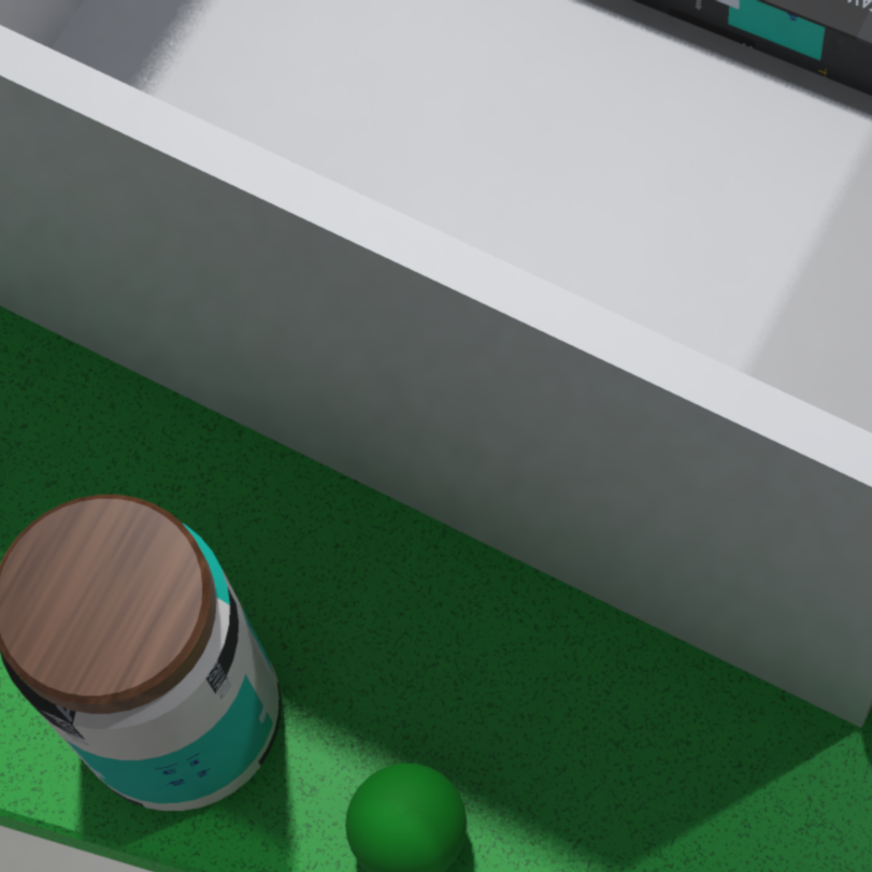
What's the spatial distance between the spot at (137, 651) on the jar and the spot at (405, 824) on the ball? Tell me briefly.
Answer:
Around 12.4 cm, point to point.
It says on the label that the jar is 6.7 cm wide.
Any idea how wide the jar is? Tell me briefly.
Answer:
6.7 cm
